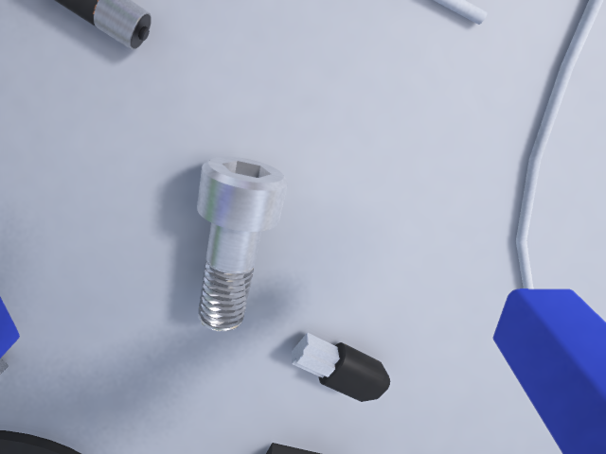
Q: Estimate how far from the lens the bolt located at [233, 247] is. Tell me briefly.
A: Roughly 105 mm from the viewpoint.
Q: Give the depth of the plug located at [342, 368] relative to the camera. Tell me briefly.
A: That's 138 mm.
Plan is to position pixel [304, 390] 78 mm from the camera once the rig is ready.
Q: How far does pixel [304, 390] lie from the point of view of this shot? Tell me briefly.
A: The camera is 160 mm from pixel [304, 390].
